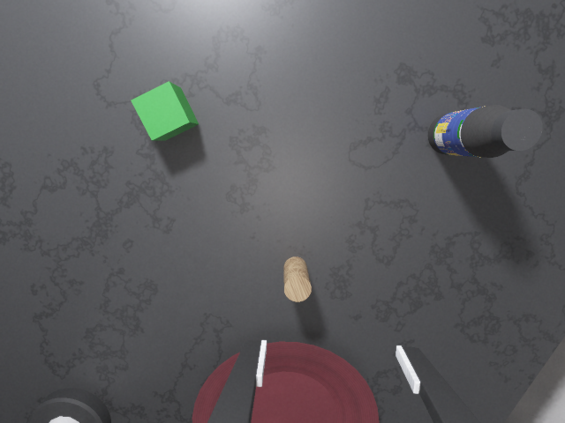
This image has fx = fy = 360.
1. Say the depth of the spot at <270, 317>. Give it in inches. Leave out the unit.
16.5
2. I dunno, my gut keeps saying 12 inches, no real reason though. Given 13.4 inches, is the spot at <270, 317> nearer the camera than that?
No
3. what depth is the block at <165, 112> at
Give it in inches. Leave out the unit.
13.2
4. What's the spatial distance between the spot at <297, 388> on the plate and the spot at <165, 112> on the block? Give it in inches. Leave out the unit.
13.5
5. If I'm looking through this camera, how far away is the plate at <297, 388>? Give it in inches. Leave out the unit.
17
